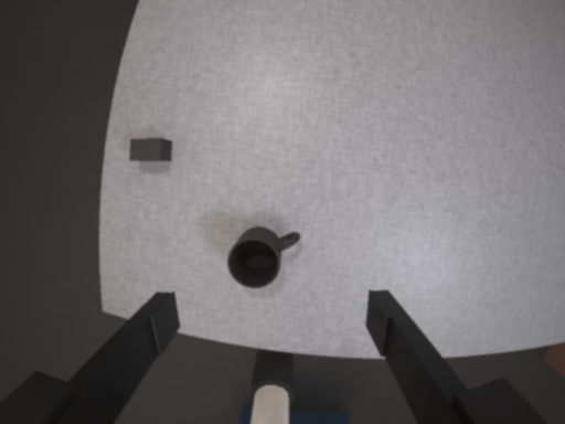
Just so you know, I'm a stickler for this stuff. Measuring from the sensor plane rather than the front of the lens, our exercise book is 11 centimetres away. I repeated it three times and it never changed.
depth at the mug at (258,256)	47.8 centimetres
